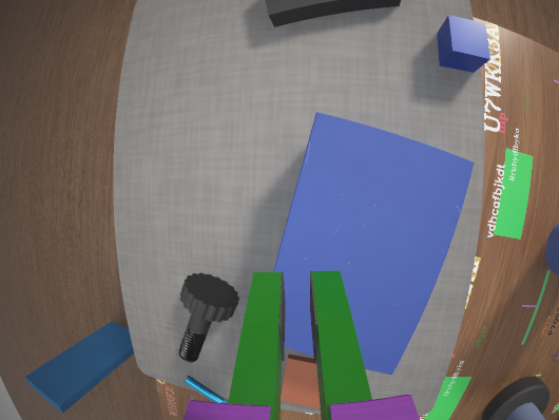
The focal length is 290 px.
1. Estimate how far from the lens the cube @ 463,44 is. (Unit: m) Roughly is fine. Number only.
0.15
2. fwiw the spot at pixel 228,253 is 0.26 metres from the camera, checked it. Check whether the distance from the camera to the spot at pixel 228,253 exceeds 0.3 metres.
no
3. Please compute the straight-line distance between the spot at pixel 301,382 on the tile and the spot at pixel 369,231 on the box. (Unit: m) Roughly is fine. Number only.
0.18
